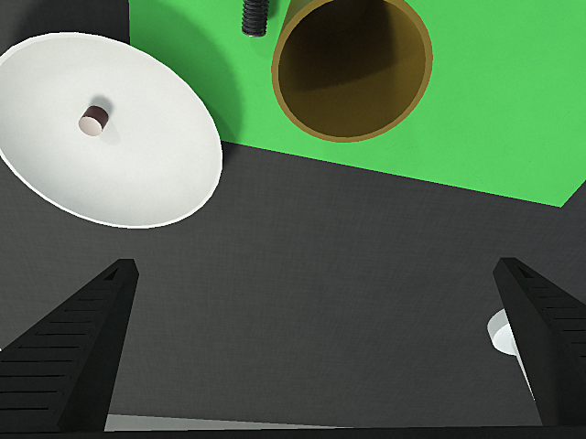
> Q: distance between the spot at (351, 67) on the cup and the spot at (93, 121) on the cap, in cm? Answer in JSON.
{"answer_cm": 18.5}
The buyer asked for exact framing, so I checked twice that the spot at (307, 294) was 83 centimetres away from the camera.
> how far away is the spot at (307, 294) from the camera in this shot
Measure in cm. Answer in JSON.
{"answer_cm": 83}
